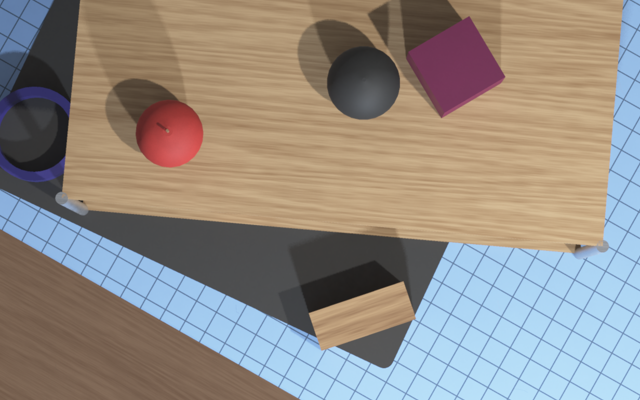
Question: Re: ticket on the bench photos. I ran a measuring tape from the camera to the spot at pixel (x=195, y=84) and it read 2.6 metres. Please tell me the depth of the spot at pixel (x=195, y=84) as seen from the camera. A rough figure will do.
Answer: 2.6 metres.

